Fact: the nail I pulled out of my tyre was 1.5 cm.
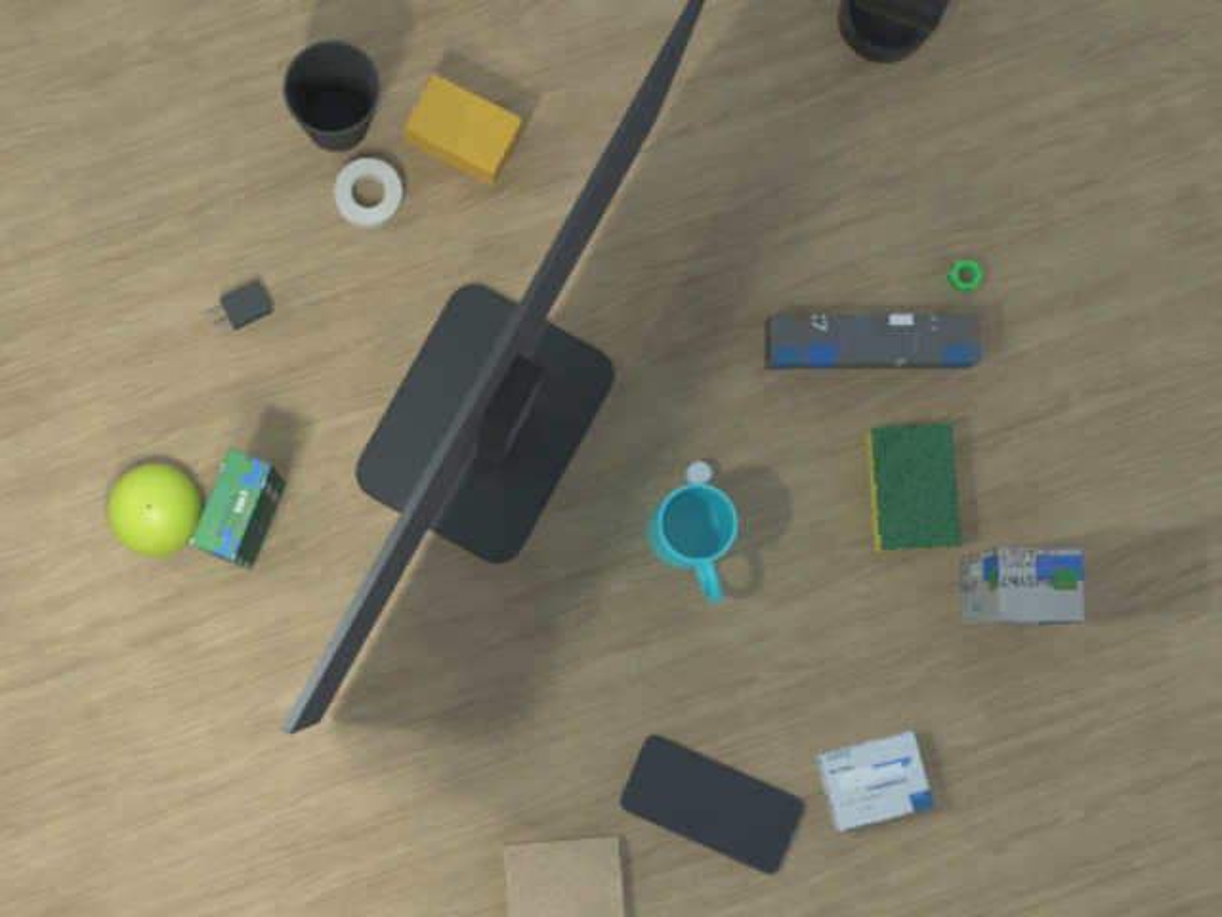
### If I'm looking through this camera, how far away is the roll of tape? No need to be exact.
Looks like 191 cm.

